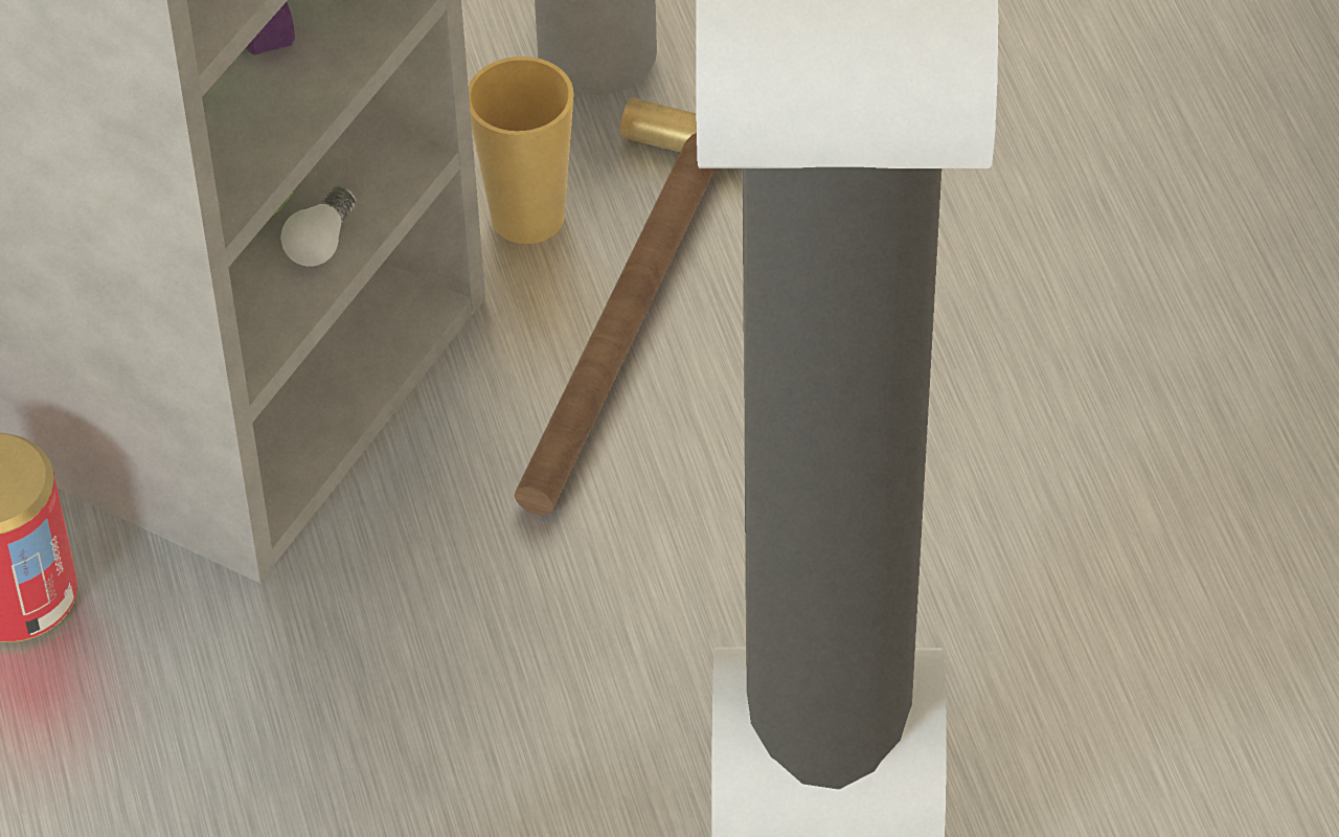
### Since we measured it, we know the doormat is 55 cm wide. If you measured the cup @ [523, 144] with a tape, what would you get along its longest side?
About 12 cm

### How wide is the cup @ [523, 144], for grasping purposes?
About 6 cm

